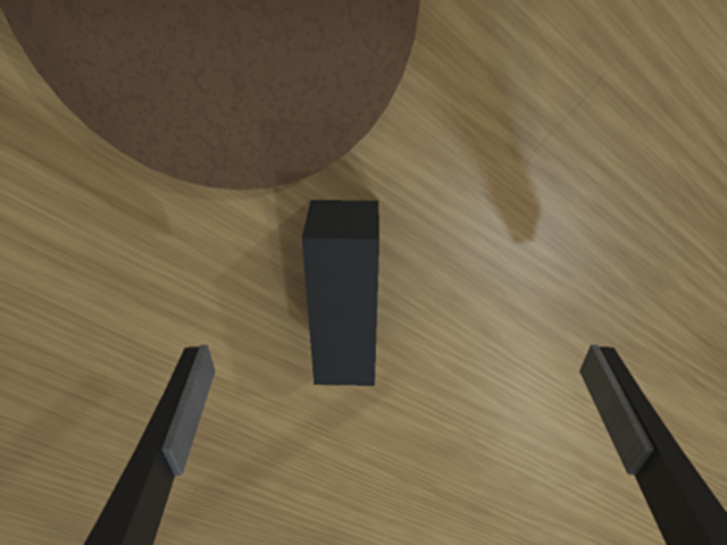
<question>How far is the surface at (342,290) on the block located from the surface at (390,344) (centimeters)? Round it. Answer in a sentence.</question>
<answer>Between the surface at (342,290) on the block and the surface at (390,344), the distance is 5 cm.</answer>
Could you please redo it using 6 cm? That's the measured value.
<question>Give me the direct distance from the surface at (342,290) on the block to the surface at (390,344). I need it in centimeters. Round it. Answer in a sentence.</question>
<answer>From the surface at (342,290) on the block to the surface at (390,344) it is 6 cm.</answer>
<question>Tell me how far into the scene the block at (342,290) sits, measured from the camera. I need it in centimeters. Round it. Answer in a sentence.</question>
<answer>The depth of the block at (342,290) is 16 cm.</answer>
